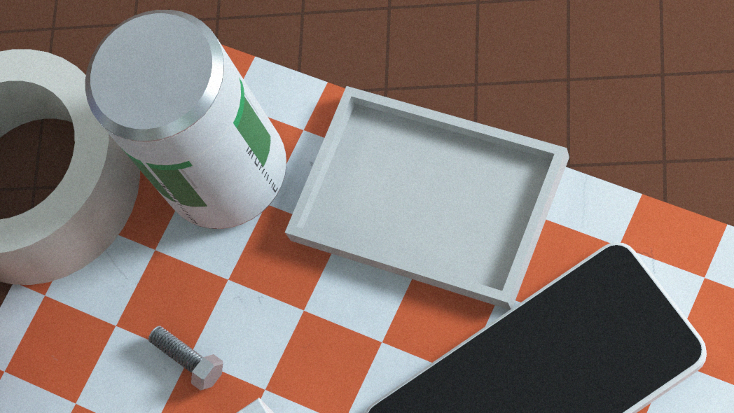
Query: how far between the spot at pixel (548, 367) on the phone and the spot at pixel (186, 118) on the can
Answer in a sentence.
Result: The vector from the spot at pixel (548, 367) on the phone to the spot at pixel (186, 118) on the can has a length of 20.6 cm.
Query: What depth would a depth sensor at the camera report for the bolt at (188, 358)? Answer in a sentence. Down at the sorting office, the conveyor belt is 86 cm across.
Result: The depth of the bolt at (188, 358) is 87.1 cm.
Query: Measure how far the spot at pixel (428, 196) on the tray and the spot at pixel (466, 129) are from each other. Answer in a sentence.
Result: Measured point to point, the spot at pixel (428, 196) on the tray and the spot at pixel (466, 129) are 3.8 cm apart.
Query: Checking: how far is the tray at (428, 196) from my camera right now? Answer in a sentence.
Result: Measured from the camera, the tray at (428, 196) is 88.5 cm away.
